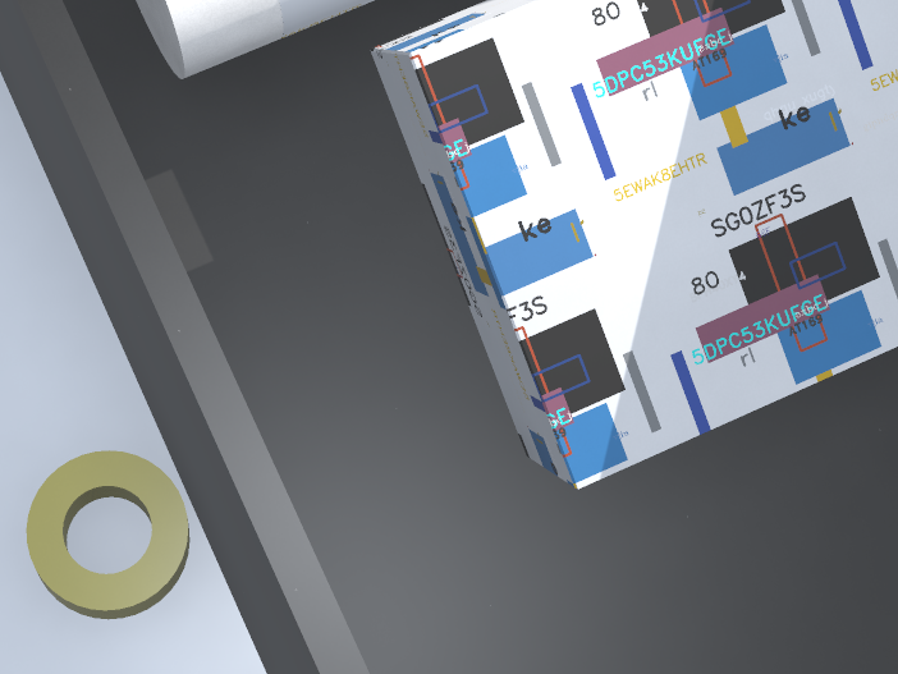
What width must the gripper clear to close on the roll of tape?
The roll of tape measures 58 mm across.

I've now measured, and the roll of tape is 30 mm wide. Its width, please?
Width-wise, the roll of tape comes in at 30 mm.

